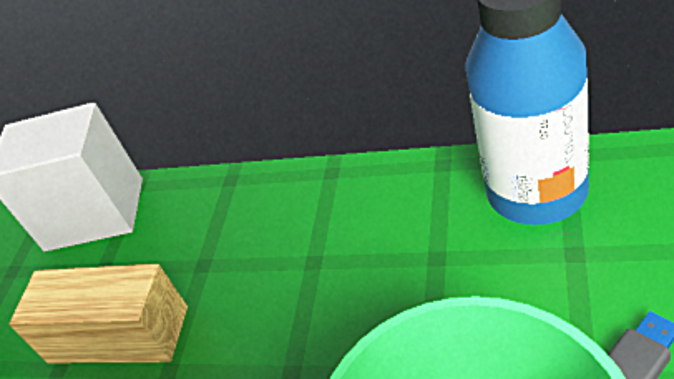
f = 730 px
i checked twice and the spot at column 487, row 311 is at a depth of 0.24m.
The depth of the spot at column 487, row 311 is 0.24m.
